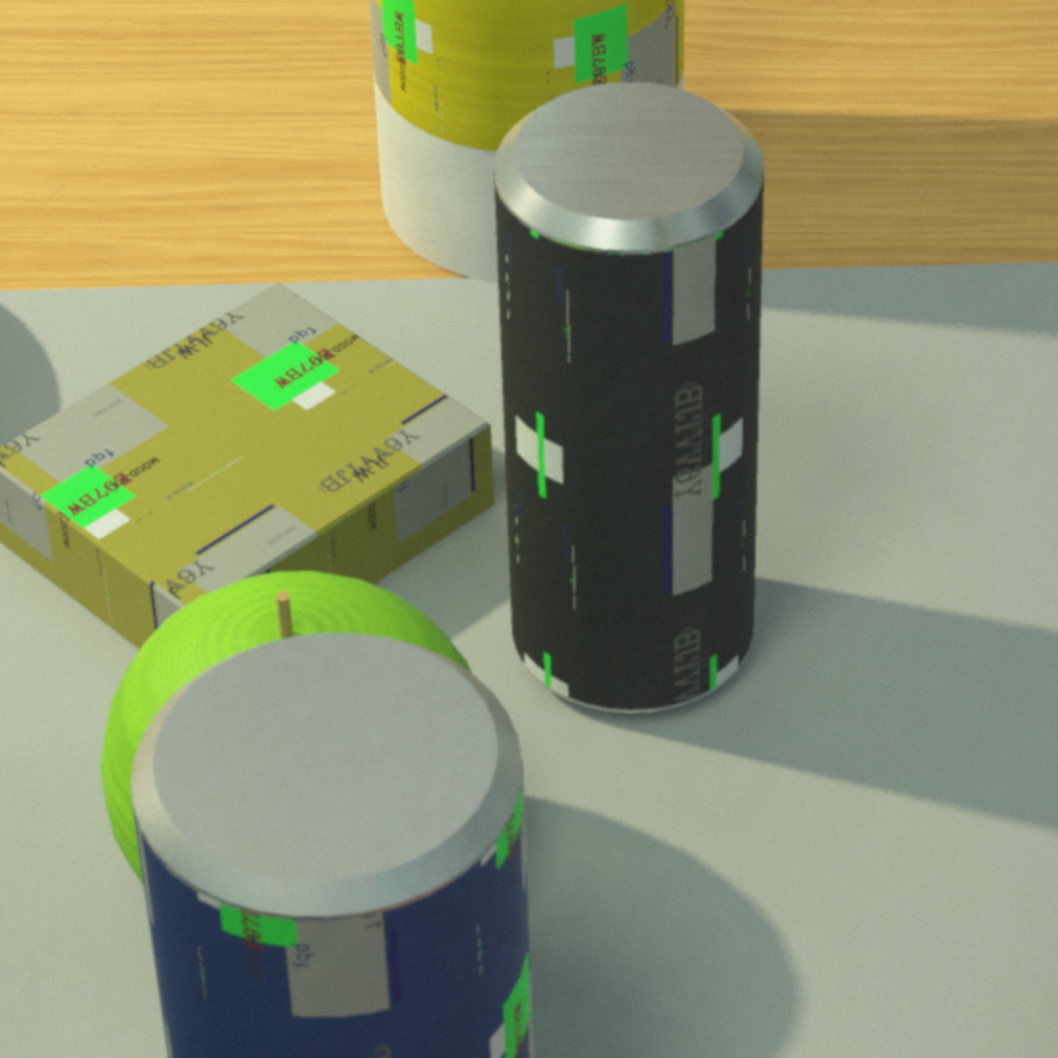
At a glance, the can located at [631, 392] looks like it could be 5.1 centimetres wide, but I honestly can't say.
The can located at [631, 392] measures 5.2 centimetres across.
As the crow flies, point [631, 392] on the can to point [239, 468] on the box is 12.4 centimetres.
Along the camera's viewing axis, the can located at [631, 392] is 74.1 centimetres out.
